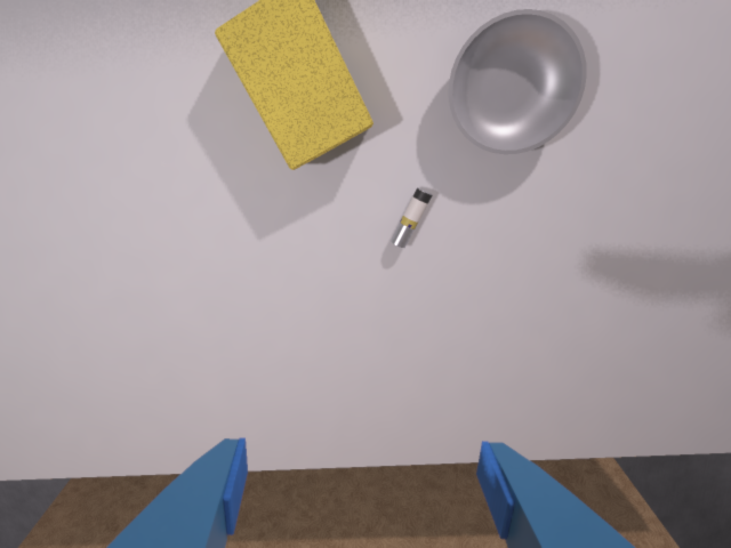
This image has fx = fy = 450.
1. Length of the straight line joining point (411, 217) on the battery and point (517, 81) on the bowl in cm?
12.8 cm
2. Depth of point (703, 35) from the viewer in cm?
34.9 cm
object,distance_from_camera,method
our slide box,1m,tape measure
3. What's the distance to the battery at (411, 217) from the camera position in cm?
37.6 cm
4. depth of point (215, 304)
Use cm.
41.5 cm
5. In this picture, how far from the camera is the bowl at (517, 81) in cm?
35.2 cm
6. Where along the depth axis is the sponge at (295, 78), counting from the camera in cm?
31.3 cm
